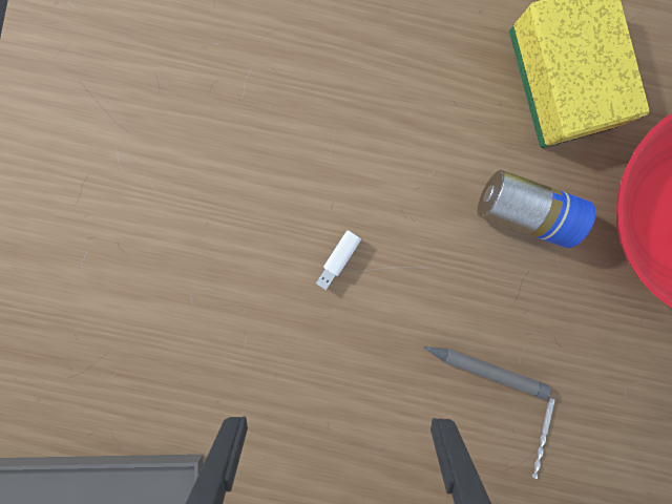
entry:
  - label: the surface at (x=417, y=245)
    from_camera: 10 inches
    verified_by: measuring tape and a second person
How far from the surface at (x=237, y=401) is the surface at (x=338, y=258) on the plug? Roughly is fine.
5 inches.
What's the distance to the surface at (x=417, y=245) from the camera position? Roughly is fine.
10 inches.
